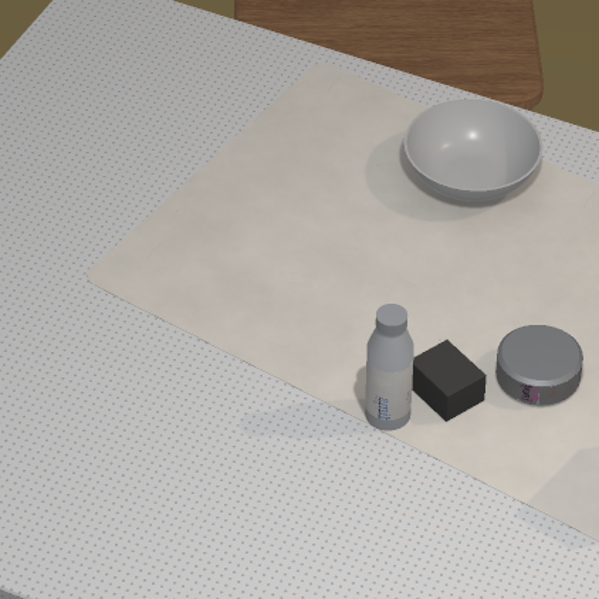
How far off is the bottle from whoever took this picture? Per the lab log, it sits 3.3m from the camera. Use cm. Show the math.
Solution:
Depth ≈ 330.0 cm (given)
Answer: 330.0 cm
